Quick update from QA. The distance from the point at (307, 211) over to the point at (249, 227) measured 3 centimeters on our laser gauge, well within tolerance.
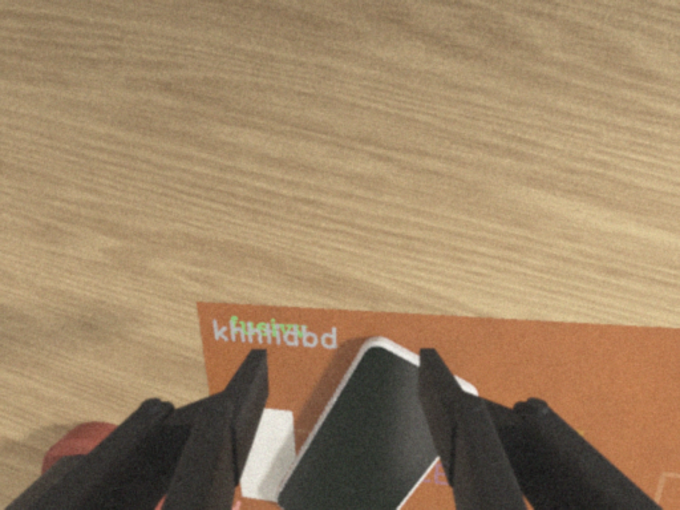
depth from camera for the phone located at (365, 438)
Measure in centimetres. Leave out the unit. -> 20
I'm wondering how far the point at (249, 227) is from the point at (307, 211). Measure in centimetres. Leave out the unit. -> 3
